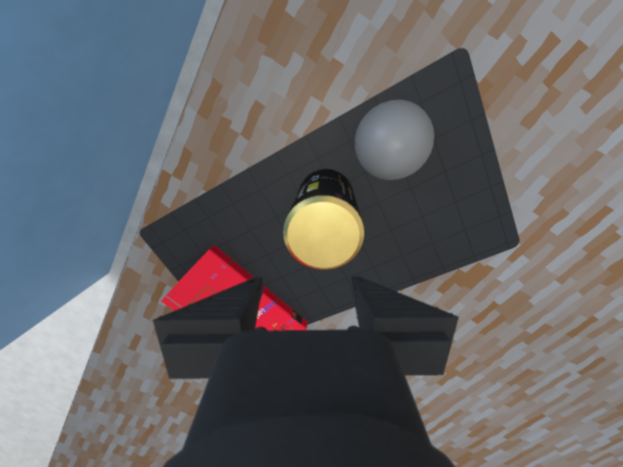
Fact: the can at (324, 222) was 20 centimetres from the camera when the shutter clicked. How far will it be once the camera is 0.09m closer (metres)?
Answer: 0.11
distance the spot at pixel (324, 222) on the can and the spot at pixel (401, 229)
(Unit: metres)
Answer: 0.155
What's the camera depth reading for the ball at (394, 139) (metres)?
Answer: 0.217
